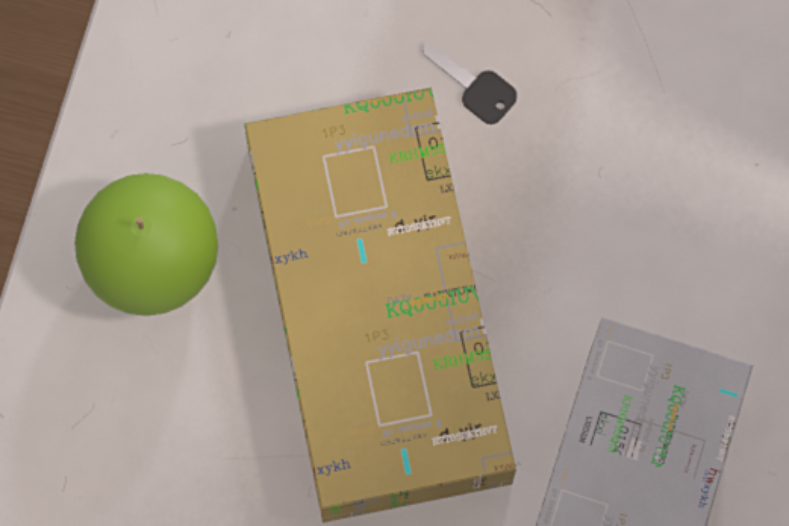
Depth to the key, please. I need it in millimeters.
1229 millimetres
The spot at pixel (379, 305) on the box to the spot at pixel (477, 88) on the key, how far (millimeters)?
125 millimetres
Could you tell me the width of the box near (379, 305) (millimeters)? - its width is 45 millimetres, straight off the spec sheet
45 millimetres
